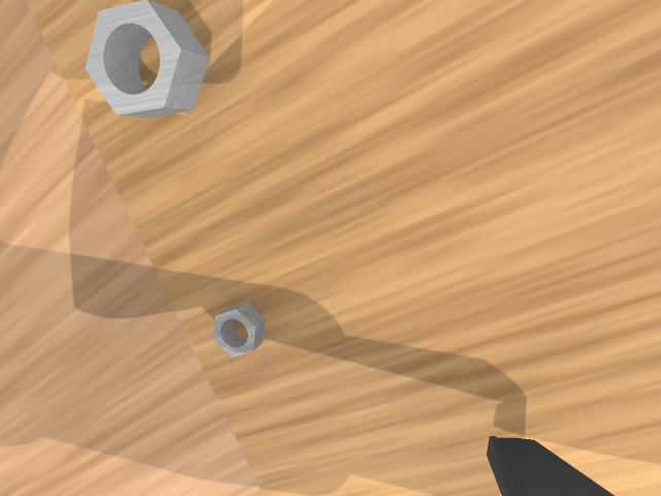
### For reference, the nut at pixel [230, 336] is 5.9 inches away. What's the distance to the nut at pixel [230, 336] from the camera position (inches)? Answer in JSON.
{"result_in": 5.9}

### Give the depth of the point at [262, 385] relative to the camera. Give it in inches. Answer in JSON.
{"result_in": 6}

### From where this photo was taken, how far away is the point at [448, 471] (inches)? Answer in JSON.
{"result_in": 5.5}

